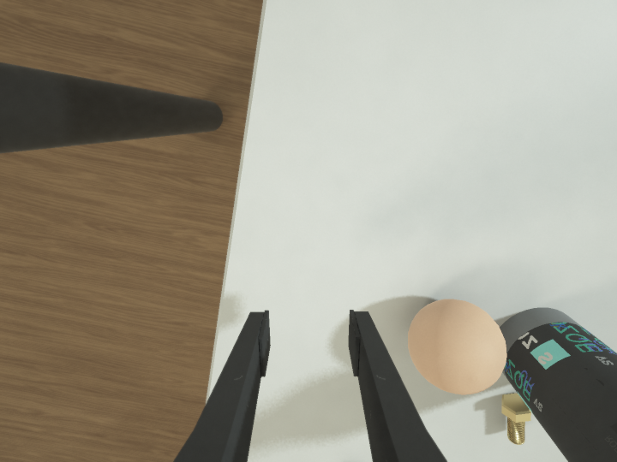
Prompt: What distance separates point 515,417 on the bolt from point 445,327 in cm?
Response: ~10.1 cm

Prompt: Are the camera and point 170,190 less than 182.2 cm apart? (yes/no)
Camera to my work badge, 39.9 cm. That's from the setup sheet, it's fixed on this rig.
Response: Yes.

